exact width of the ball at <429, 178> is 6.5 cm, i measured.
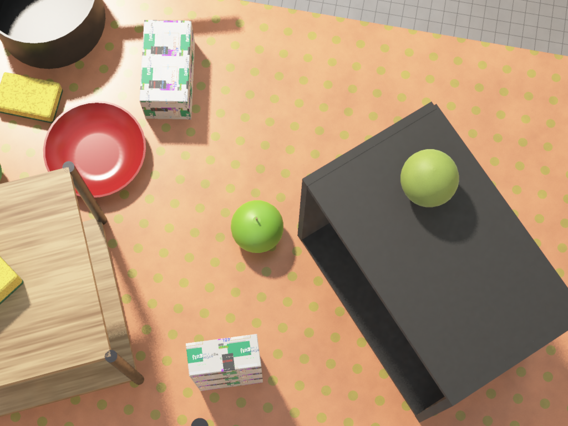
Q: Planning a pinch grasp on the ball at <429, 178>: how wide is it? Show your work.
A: Physical size = 6.5 cm (given)
No estimate is needed, so the answer is 6.5 cm.
